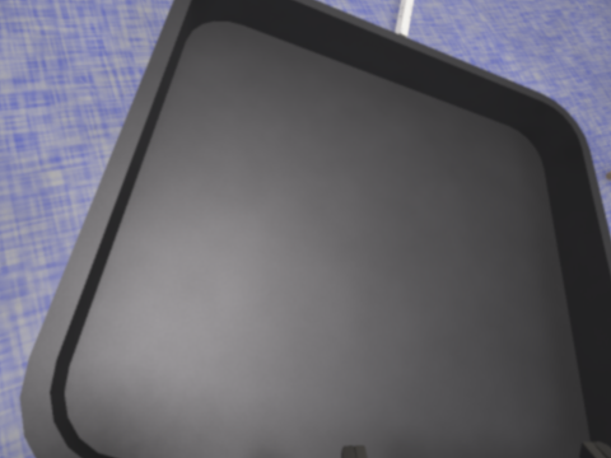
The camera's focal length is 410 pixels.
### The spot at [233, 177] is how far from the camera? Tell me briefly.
The depth is 7.1 in.

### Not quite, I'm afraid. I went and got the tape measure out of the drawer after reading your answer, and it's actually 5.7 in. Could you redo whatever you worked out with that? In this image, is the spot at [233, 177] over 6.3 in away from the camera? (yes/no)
No

